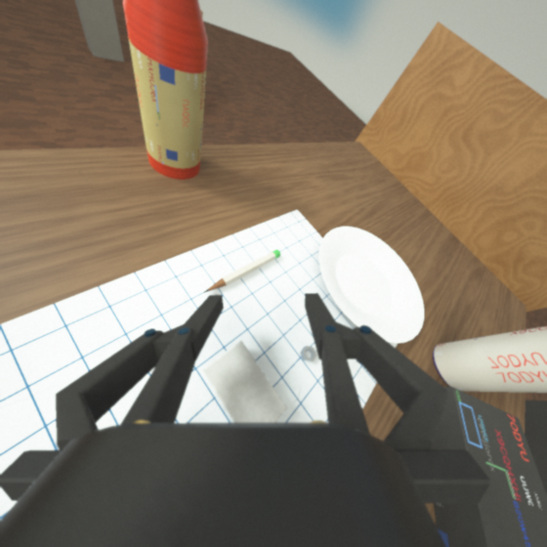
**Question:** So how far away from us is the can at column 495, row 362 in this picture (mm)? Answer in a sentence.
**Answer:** It's 190 mm away.

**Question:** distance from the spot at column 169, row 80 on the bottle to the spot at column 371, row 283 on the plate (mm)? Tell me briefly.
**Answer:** Roughly 294 mm.

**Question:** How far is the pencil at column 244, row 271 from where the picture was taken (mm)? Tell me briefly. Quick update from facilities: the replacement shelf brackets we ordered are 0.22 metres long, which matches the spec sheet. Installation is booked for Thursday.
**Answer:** 193 mm from the camera.

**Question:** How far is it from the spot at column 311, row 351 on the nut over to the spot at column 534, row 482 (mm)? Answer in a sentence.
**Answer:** The distance is about 221 mm.

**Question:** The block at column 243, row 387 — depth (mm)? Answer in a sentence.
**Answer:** The block at column 243, row 387 sits about 133 mm away.

